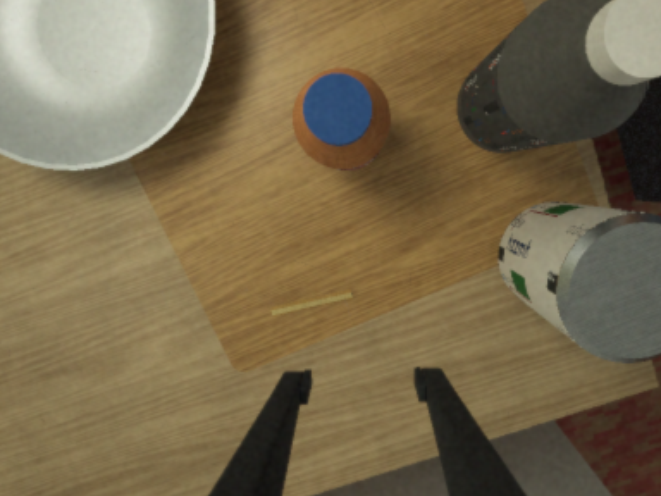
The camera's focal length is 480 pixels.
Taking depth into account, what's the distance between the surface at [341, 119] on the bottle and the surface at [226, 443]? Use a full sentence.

The direct distance between the surface at [341, 119] on the bottle and the surface at [226, 443] works out to 269 mm.

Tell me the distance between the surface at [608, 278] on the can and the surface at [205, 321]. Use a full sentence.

The distance from the surface at [608, 278] on the can to the surface at [205, 321] is 261 mm.

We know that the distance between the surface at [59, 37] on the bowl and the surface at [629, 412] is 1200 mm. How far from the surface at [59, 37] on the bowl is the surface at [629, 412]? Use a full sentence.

The Euclidean distance from the surface at [59, 37] on the bowl to the surface at [629, 412] measures 1200 mm.

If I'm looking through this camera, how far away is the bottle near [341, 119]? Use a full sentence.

The bottle near [341, 119] sits 210 mm from the camera.

